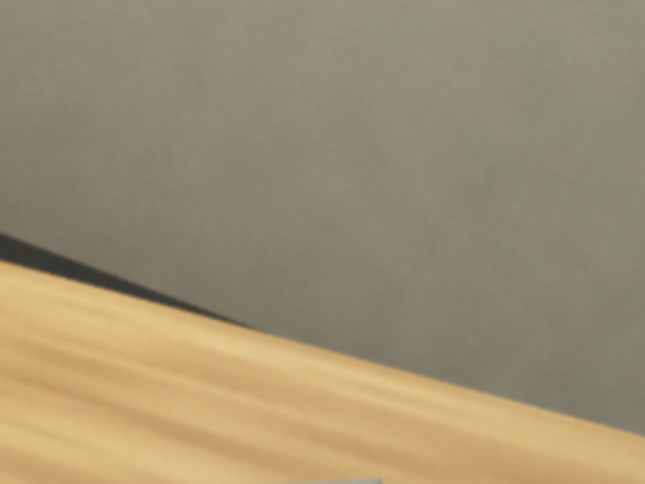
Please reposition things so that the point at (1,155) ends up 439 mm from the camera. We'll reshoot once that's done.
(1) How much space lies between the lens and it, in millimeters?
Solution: about 951 mm
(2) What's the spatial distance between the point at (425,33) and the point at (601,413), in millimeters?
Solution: about 501 mm
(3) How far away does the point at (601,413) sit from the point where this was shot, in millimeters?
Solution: about 920 mm
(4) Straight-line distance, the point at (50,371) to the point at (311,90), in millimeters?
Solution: about 502 mm
